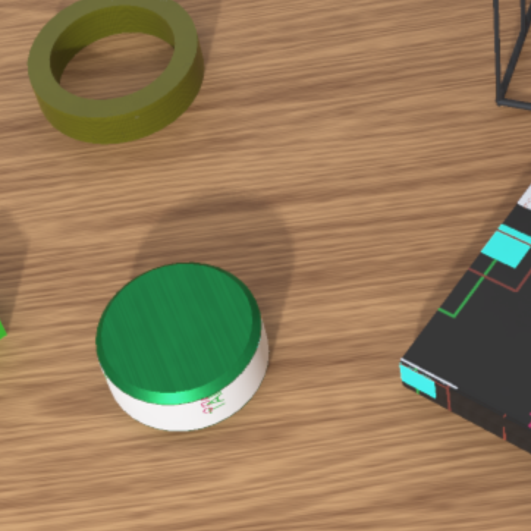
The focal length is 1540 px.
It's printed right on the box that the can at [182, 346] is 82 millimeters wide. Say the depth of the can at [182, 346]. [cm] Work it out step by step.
Physical size ≈ 8.2 cm (from the question)
Endpoints: (104, 372), (261, 320)
Size in the image = √((261 − 104)² + (372 − 320)²) = 165 px
Distance from the camera = focal length × physical size ÷ size in the image = 1540 × 8.2 ÷ 165 = 76.5 cm
